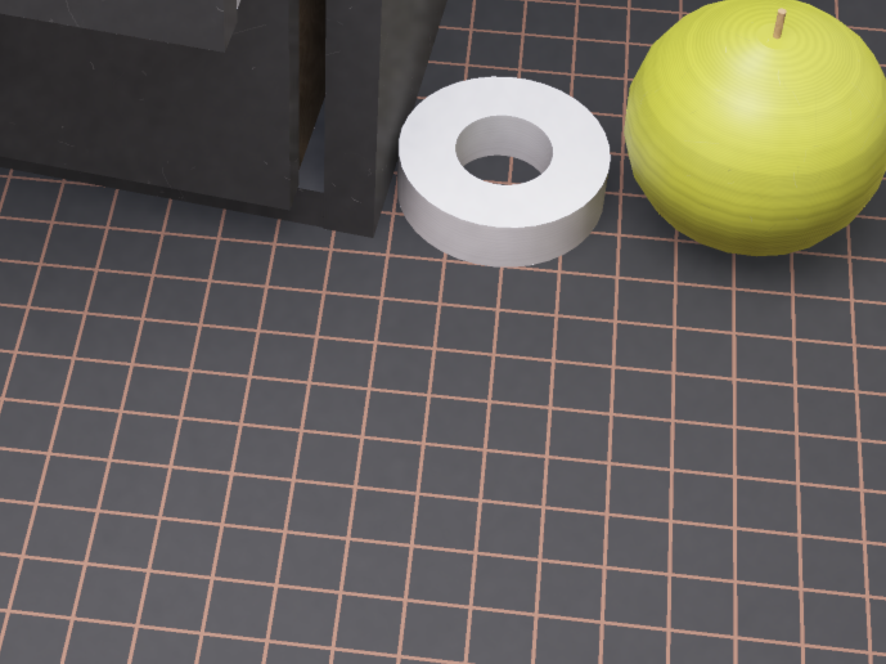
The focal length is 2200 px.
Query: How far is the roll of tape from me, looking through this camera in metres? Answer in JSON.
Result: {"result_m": 0.7}
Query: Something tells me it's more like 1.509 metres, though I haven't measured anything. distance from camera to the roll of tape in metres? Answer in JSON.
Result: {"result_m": 0.7}
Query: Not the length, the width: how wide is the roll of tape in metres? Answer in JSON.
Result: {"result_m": 0.067}
